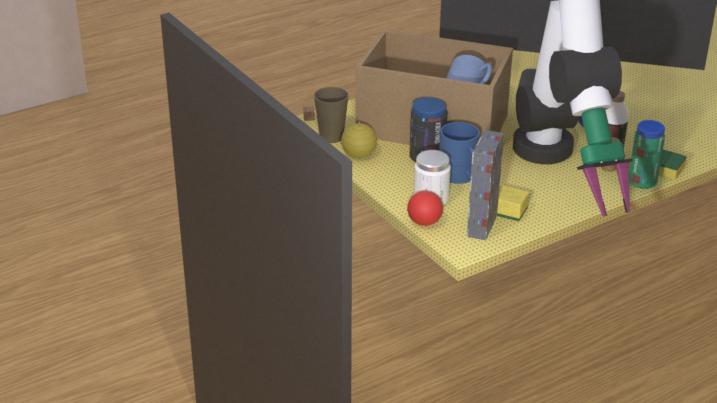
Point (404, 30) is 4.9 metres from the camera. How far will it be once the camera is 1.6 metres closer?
3.3 metres

